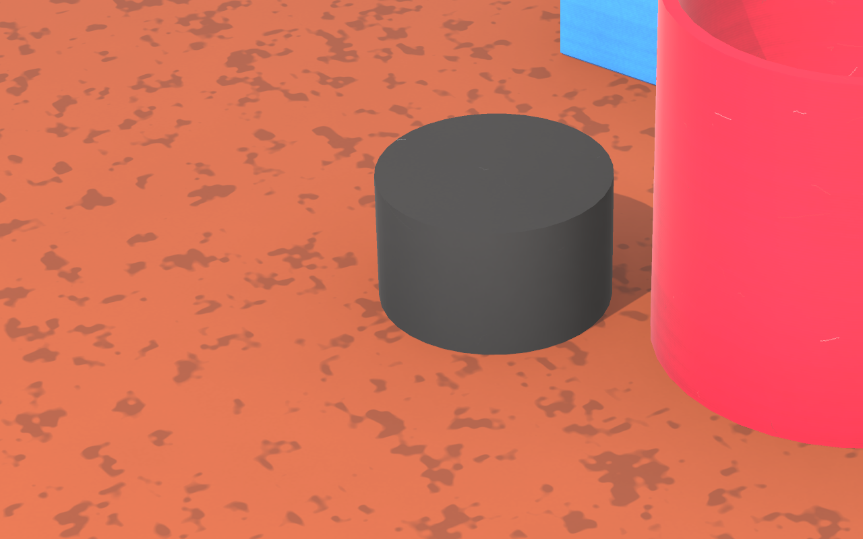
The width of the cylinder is 49 millimeters.
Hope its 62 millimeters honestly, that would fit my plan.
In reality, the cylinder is 49 millimeters wide.
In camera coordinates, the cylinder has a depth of 517 millimeters.
